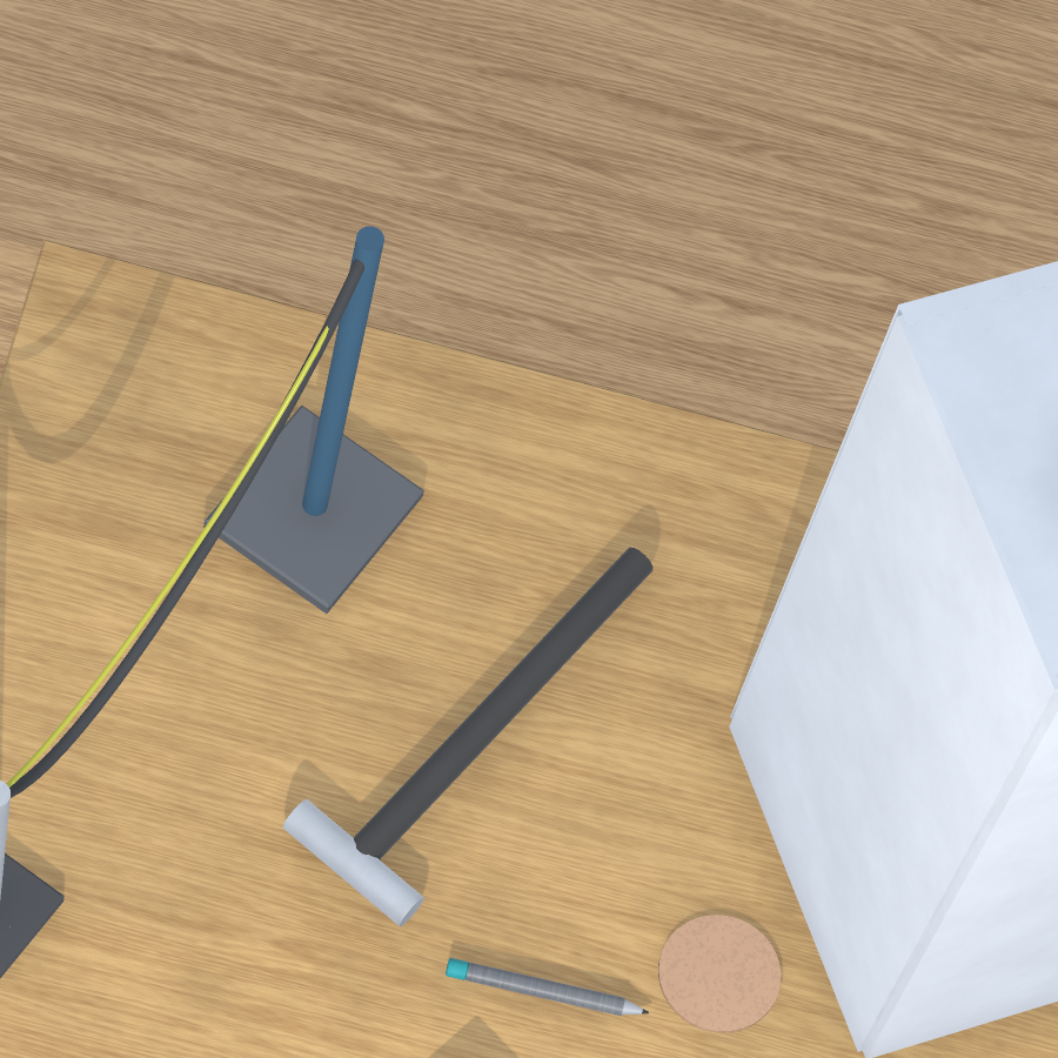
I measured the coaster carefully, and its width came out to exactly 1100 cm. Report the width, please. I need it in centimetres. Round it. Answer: I think there's been a mix-up: it looks like 9 cm, not 1100 cm.
